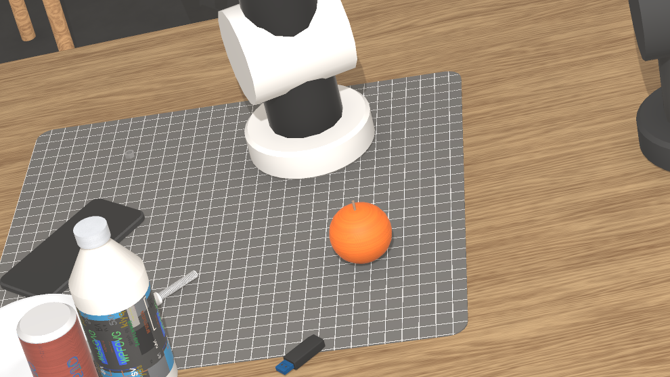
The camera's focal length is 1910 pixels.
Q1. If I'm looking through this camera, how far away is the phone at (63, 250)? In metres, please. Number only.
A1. 1.93

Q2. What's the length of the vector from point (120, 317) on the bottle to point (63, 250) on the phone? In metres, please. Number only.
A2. 0.28

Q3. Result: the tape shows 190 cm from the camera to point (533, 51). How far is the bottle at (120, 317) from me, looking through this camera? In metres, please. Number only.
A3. 1.52

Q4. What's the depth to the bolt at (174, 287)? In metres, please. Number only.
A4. 1.68

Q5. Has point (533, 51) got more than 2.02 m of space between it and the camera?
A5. No

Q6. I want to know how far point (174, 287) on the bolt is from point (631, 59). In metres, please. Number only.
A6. 0.51

